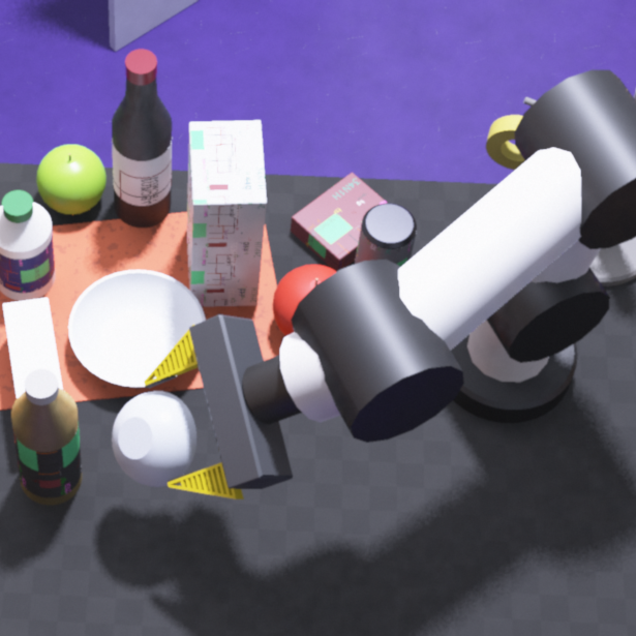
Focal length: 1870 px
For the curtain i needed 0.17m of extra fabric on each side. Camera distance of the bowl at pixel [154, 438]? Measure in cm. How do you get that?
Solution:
Real size ≈ 7.9 cm
Edges: (118, 462), (191, 415)
Size in pixels = √((191 - 118)² + (462 - 415)²) = 87 px
Distance = focal length × real size / size in pixels = 1870 × 7.9 / 87 = 169.8 cm
